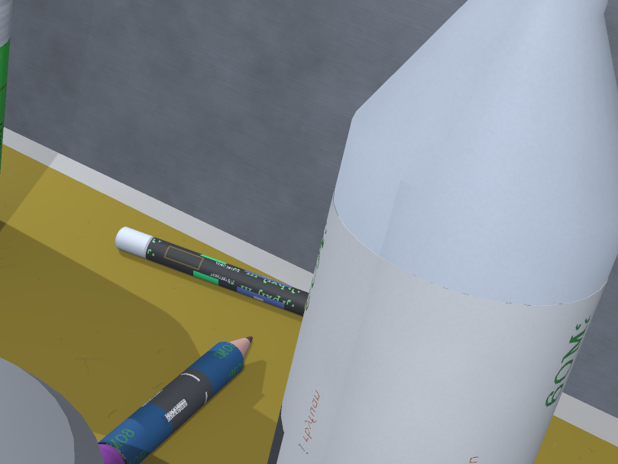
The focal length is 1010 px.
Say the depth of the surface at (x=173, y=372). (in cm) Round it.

Estimated at 36 centimeters.

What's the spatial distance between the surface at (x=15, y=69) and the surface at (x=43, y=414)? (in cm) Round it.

About 88 centimeters apart.

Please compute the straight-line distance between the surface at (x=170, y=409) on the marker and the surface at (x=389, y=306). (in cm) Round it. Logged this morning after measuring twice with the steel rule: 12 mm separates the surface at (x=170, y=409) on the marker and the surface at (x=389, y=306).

I think there's been a mix-up: it looks like 12 centimeters, not 12 mm.

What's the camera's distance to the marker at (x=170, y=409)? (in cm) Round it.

Approximately 32 centimeters.

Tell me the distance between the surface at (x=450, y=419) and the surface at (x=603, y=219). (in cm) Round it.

approx 6 centimeters

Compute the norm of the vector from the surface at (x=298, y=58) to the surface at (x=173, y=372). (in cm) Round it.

Straight line: 48 centimeters.

